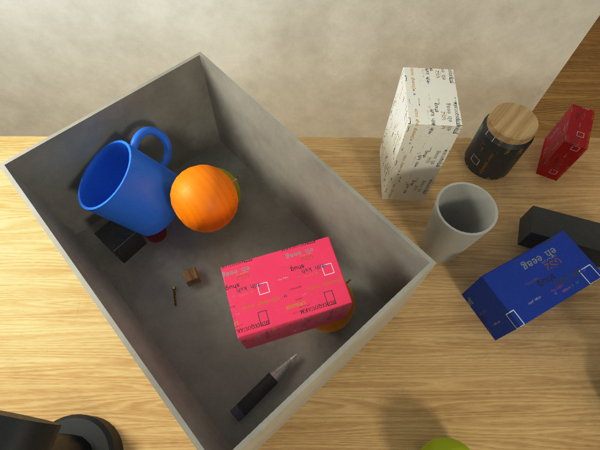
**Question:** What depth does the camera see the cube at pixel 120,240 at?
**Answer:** It's roughly 55.2 centimetres from the lens.

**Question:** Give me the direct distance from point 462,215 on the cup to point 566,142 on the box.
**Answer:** I'd say 18.5 centimetres.

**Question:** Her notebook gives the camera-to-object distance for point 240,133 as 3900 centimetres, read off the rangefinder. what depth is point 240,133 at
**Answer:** It looks closer to 58.8 centimetres, so I'd double-check that 3900 centimetres.

